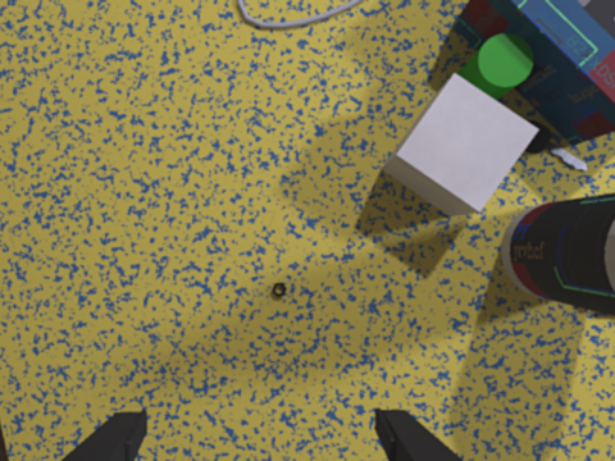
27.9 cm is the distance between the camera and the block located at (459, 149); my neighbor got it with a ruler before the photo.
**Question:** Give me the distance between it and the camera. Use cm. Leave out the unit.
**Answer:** 27.9

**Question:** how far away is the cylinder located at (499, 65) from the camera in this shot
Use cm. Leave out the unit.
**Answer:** 28.6

